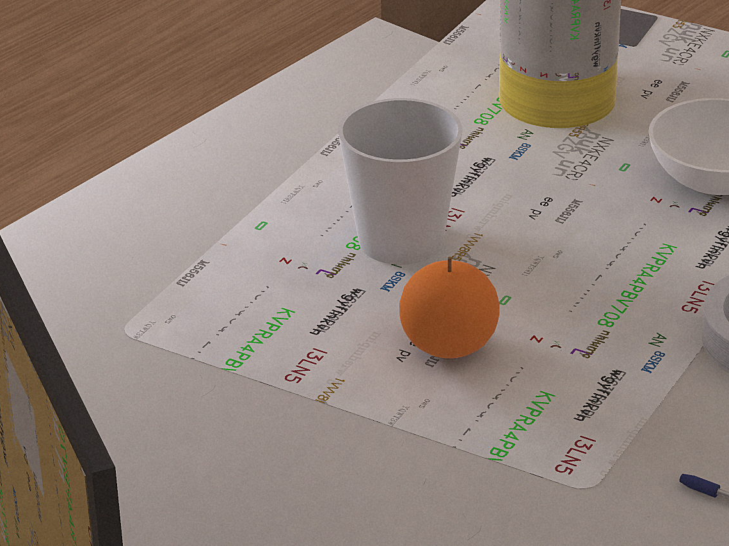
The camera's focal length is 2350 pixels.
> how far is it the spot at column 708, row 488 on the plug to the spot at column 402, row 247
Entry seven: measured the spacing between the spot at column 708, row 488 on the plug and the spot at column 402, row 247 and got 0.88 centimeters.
That 0.88 centimeters doesn't fit this picture. I'd estimate 30 centimeters.
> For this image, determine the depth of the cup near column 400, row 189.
155 centimeters
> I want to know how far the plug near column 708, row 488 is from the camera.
138 centimeters
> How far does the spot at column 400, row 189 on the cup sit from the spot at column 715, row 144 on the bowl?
28 centimeters
